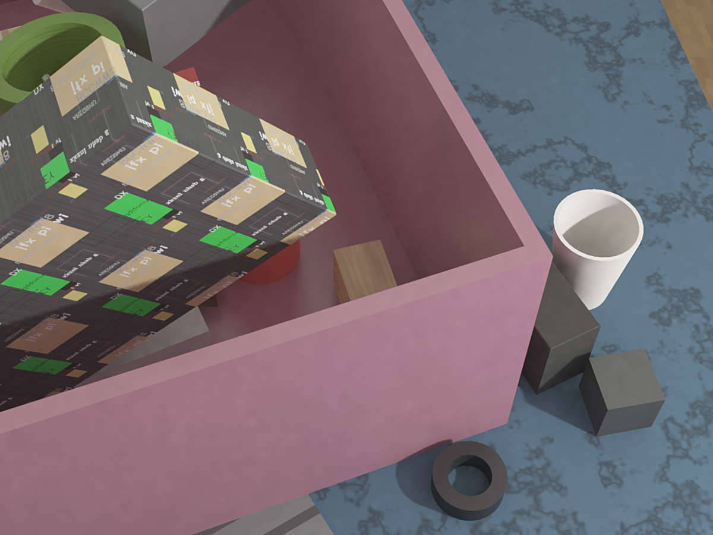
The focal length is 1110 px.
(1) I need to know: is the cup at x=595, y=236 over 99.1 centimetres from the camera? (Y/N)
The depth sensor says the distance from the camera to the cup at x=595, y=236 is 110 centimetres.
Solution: Y
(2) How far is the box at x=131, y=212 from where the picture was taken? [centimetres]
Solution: About 77.8 centimetres
